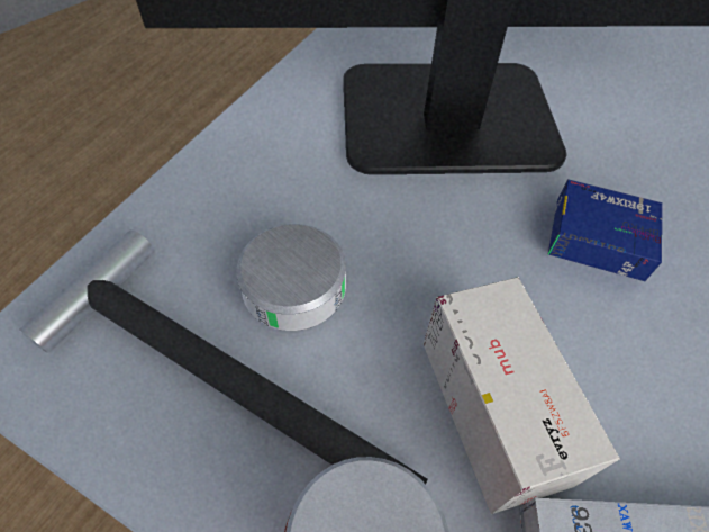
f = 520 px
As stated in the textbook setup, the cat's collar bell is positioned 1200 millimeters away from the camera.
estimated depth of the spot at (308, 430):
337 millimeters
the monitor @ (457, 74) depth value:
476 millimeters
